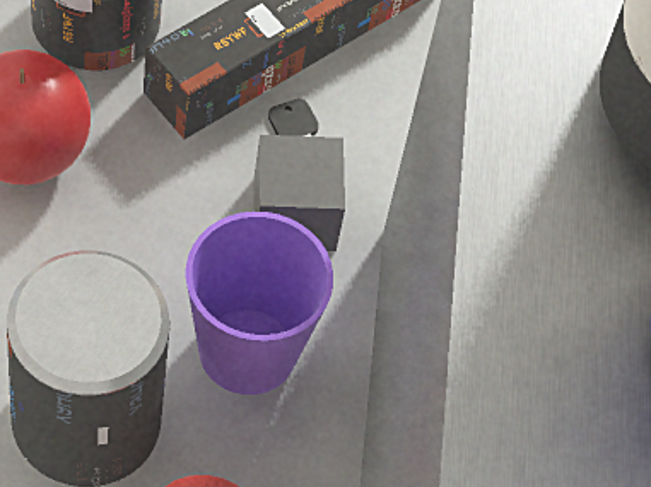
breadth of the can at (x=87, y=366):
70 mm
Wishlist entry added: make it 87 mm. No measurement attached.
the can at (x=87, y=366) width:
70 mm
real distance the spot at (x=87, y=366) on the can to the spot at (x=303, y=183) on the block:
189 mm
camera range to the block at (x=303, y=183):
1089 mm
